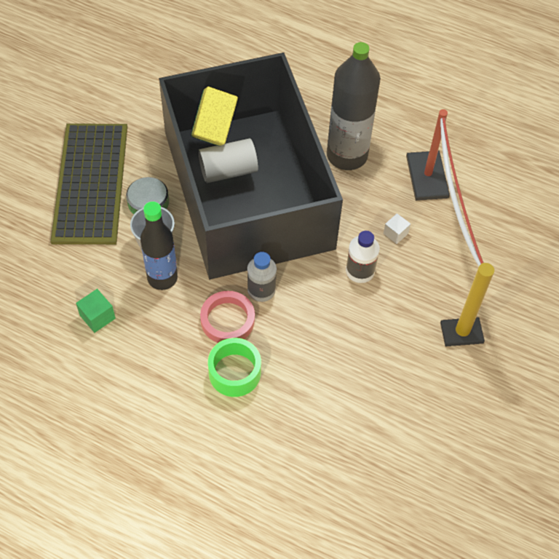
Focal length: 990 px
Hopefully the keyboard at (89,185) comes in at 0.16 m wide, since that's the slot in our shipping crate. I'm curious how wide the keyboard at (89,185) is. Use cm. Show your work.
Depth ≈ 201.5 cm
Endpoints: (58, 181), (122, 187)
Span in pixels = √((122 − 58)² + (187 − 181)²) = 64 px
Physical span = depth × span in pixels ÷ focal length = 201.5 × 64 ÷ 990 = 13.0 cm
